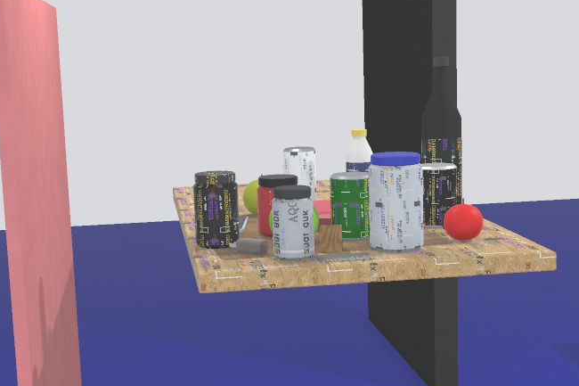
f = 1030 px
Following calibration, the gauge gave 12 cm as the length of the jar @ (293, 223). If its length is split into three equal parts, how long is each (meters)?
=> 0.04 meters
